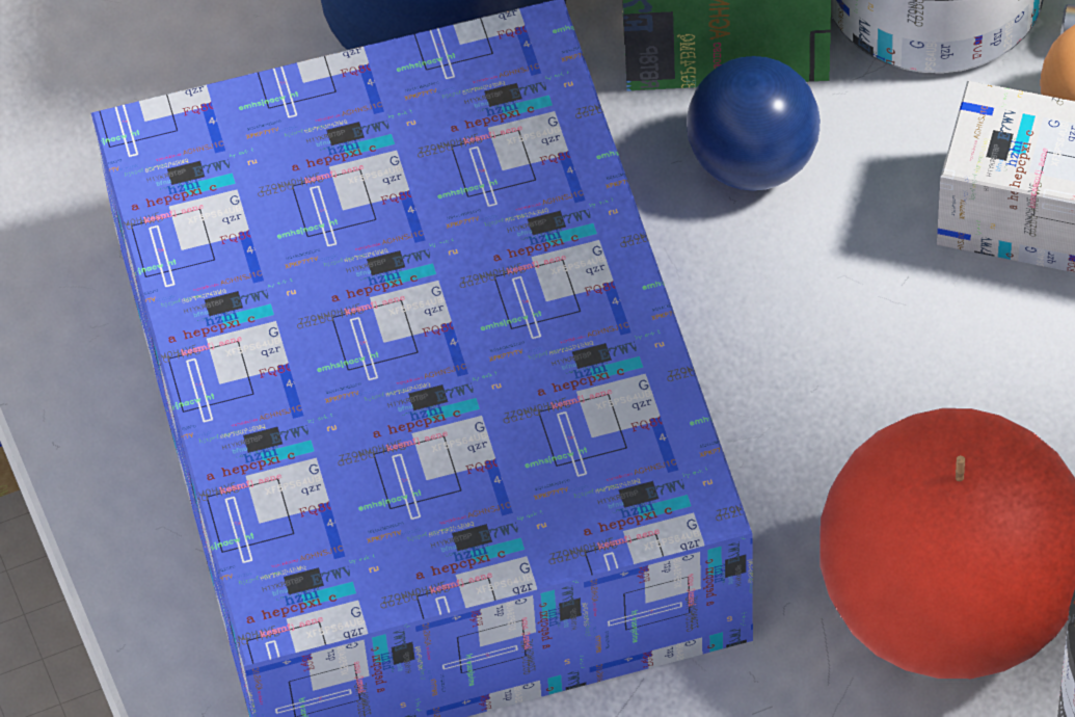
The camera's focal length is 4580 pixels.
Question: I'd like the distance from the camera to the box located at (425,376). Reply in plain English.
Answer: Estimated at 4.5 feet.

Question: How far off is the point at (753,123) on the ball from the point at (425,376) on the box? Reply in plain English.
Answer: Around 0.5 feet, point to point.

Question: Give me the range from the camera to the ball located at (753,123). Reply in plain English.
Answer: 4.8 feet from the camera.

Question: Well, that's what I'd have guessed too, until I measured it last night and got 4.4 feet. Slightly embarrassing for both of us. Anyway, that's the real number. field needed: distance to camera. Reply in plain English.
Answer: The camera is 4.4 feet from the ball located at (753,123).

